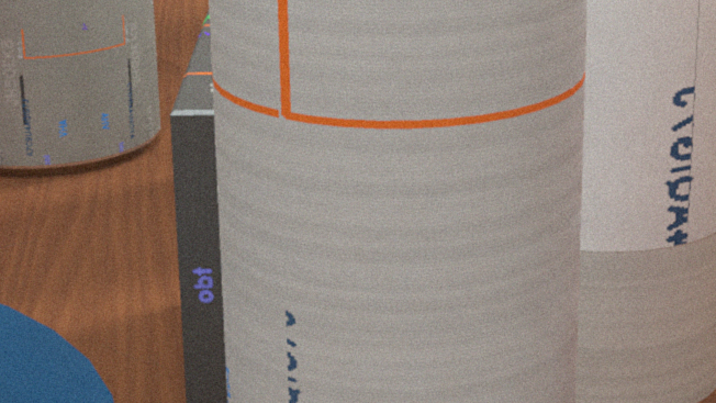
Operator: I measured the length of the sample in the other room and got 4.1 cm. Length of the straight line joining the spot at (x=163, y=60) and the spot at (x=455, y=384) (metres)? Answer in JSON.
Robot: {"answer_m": 0.444}
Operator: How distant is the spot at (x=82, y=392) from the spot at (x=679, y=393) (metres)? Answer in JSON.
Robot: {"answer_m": 0.131}
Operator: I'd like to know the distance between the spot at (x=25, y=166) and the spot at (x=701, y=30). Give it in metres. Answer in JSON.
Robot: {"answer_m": 0.252}
